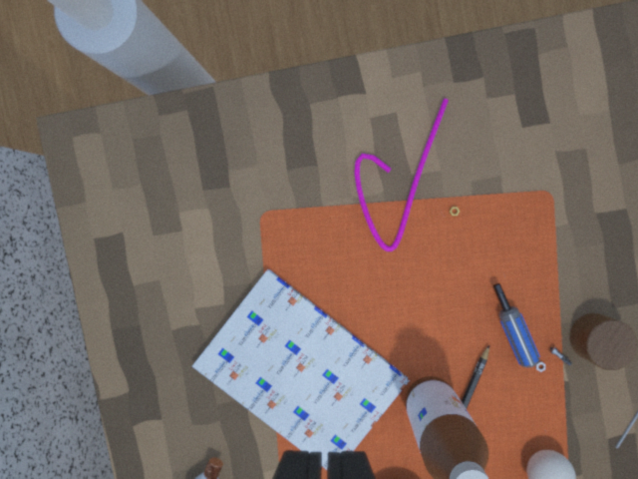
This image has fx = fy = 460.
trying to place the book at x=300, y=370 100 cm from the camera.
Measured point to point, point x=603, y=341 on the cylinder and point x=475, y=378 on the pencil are 14.2 cm apart.
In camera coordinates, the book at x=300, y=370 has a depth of 52.6 cm.
